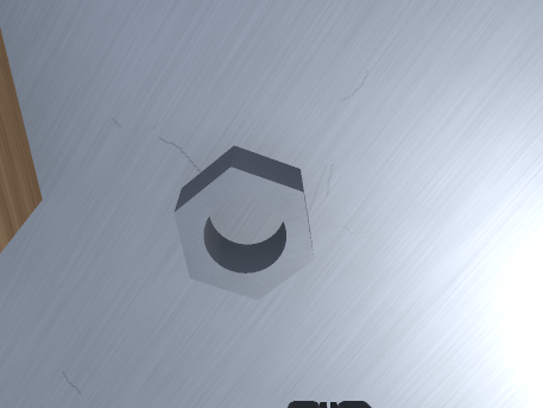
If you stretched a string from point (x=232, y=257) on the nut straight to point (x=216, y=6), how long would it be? 7.6 centimetres
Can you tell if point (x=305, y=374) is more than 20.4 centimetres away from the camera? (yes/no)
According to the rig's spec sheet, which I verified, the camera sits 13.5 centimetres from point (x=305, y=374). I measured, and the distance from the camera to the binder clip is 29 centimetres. no
